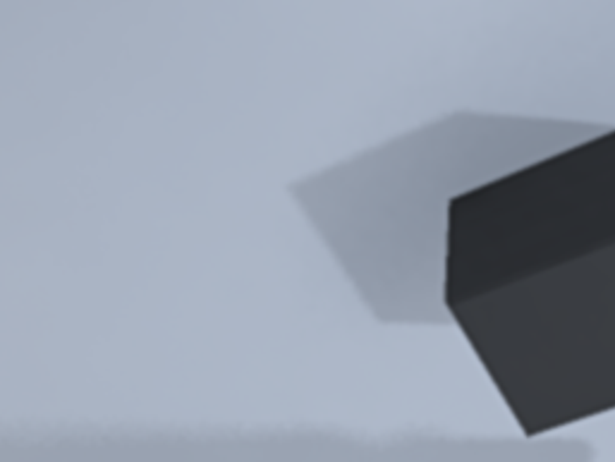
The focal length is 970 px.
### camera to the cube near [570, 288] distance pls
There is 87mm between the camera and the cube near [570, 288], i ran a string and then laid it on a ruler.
87mm

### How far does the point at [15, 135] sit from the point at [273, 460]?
about 53mm

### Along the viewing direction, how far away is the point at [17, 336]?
about 126mm

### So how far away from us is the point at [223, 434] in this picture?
about 131mm

